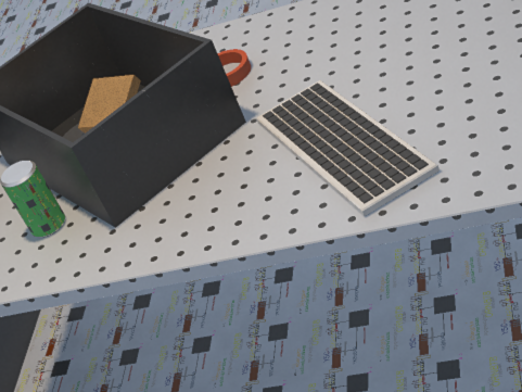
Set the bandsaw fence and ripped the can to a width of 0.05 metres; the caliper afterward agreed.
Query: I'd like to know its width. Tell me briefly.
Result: Measured across, the can comes to 0.05 metres.
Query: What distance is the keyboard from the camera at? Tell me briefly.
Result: The distance between the lens and the keyboard is 1.26 metres.
